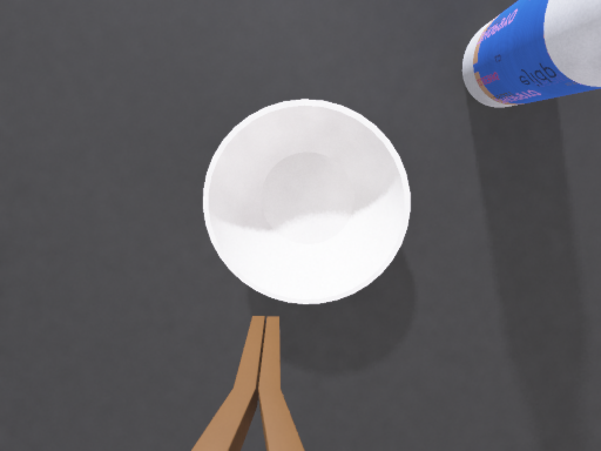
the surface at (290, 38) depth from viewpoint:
198 millimetres.
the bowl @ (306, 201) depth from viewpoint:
217 millimetres.
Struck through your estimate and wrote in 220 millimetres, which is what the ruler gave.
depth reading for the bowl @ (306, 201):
220 millimetres.
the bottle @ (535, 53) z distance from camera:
133 millimetres.
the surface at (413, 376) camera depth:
250 millimetres.
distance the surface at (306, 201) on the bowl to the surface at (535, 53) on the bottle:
136 millimetres.
